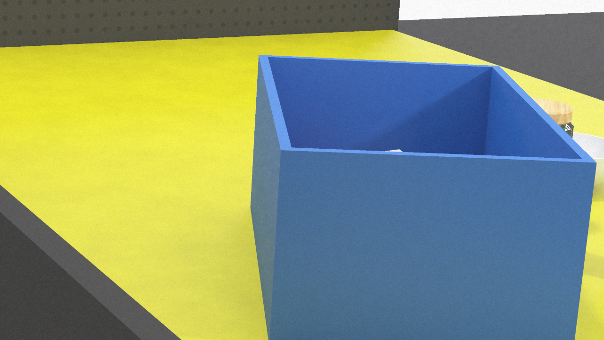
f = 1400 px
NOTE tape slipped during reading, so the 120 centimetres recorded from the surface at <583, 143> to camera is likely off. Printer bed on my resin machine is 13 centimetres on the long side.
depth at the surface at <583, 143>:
174 centimetres
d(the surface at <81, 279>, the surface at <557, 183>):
47 centimetres
